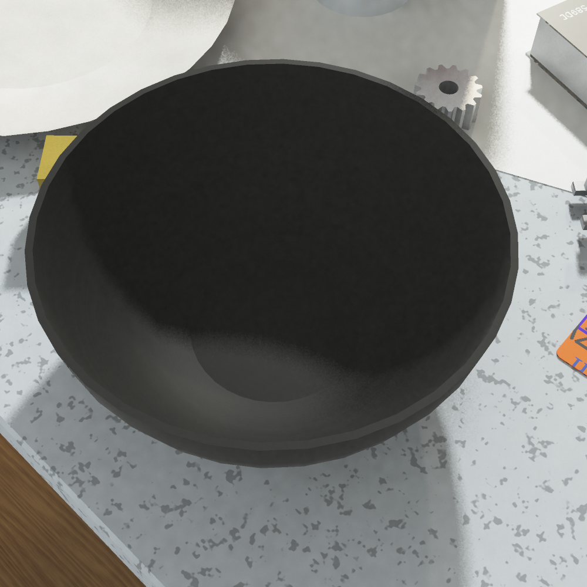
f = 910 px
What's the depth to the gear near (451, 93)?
Roughly 0.492 meters.
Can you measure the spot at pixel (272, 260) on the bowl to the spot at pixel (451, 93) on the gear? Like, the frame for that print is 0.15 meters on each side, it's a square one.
Roughly 0.145 meters.
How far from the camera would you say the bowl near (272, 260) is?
Roughly 0.435 meters.
